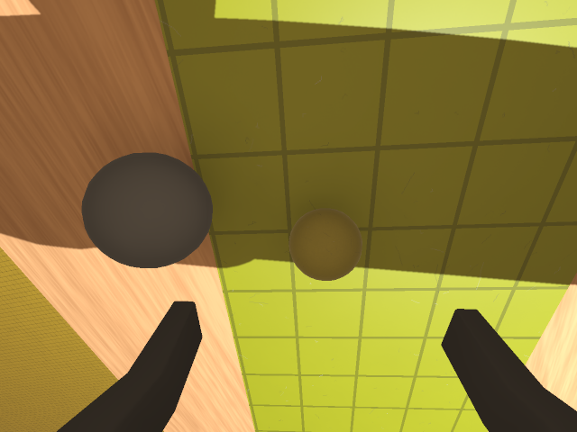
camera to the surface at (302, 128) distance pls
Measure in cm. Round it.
14 cm
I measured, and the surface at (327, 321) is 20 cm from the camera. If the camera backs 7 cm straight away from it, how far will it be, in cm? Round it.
27 cm
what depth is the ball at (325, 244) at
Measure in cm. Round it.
13 cm
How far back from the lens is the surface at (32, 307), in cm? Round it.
138 cm
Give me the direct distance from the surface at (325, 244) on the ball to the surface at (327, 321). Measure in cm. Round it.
10 cm
